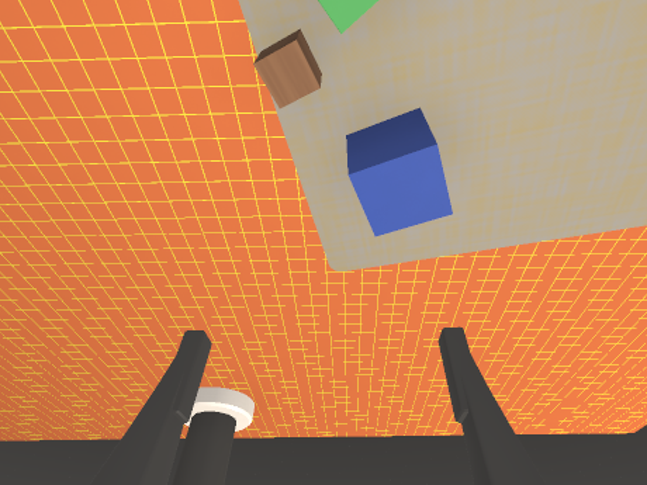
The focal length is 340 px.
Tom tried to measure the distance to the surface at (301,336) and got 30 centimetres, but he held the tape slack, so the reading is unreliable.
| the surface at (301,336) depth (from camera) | 34 centimetres |
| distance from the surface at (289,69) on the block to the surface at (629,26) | 16 centimetres |
